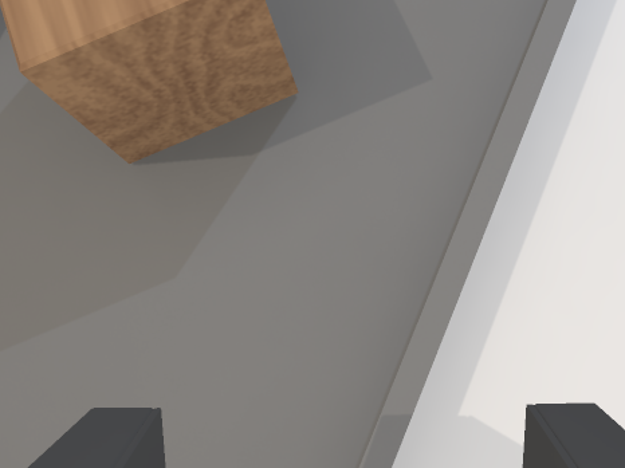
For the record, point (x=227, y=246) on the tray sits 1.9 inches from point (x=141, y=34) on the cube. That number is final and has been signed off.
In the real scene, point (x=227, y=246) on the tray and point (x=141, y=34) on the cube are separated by 1.9 inches, point to point.
